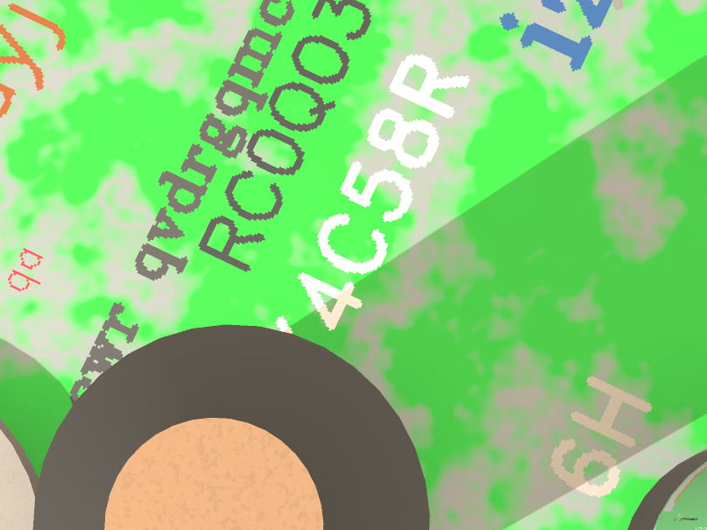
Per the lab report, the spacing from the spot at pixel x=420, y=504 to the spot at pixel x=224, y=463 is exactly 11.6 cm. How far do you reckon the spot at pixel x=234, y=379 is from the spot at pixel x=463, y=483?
~22.4 cm.
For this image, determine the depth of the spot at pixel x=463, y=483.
~58.9 cm.
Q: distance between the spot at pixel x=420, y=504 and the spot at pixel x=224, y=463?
11.6 cm.
